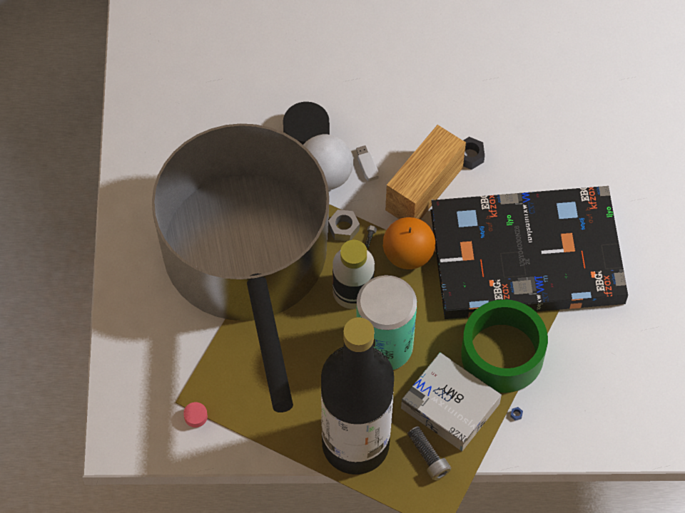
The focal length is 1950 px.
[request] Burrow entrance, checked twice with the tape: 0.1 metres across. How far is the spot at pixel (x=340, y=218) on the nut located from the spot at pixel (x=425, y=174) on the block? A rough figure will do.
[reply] 0.1 metres.
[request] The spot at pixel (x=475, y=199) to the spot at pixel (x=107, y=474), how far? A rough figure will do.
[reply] 0.5 metres.
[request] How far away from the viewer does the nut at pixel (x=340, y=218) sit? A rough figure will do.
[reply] 2.3 metres.
